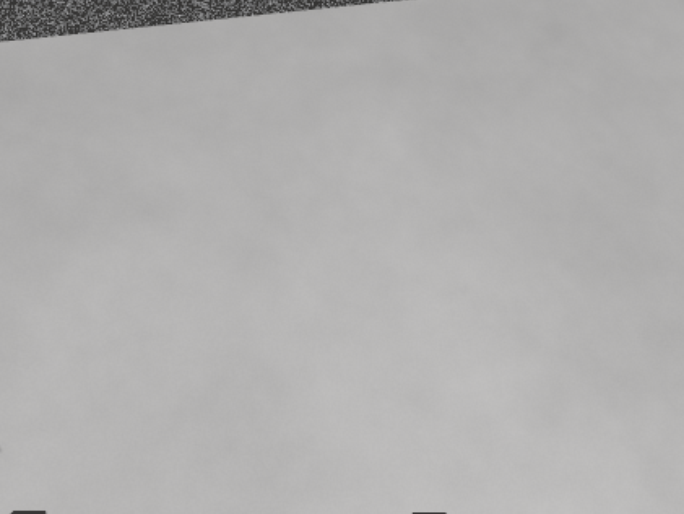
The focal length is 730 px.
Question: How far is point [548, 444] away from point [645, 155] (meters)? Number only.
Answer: 0.147

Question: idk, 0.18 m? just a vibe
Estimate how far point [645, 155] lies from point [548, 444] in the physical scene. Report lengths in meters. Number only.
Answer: 0.147

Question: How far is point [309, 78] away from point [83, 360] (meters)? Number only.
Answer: 0.152

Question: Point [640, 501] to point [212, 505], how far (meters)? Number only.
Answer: 0.147

